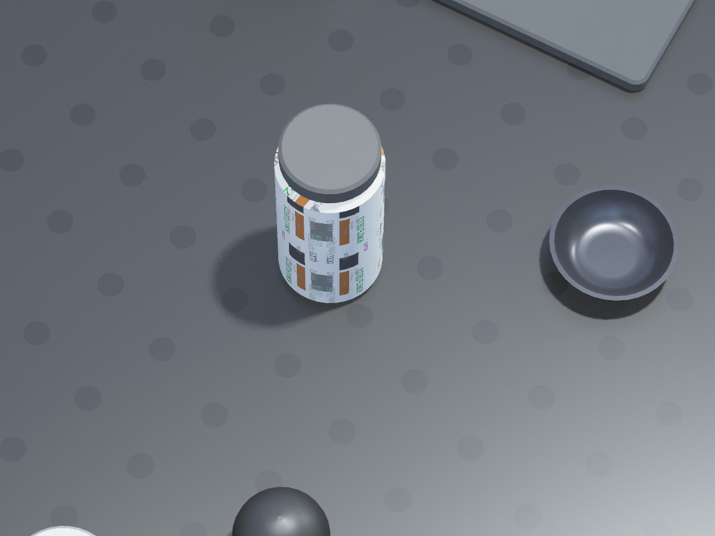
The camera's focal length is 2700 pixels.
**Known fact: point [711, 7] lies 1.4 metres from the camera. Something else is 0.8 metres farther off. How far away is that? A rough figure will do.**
2.2 metres

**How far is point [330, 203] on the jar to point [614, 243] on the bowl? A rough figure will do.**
0.2 metres

